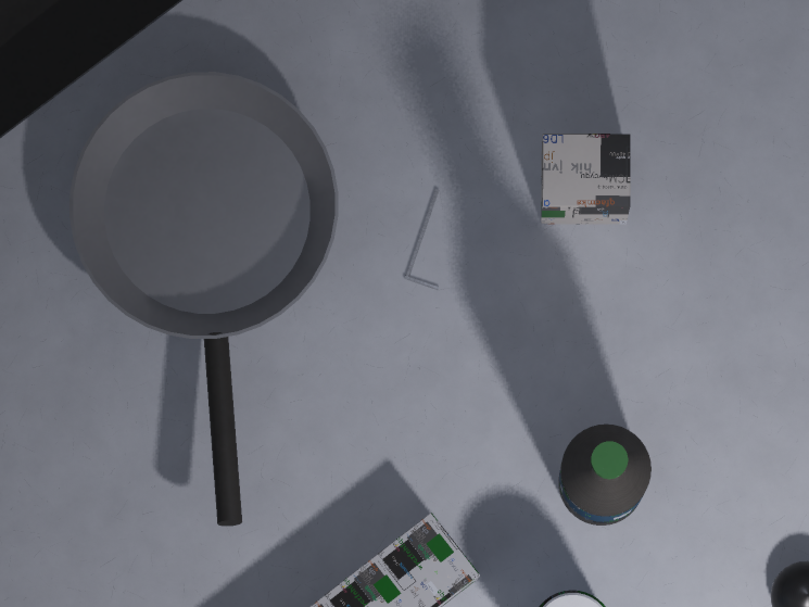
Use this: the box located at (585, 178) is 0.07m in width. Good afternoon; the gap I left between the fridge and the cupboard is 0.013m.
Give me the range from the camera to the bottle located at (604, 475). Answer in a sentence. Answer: It's 3.11m away.
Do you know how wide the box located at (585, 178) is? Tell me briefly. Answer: 0.07m
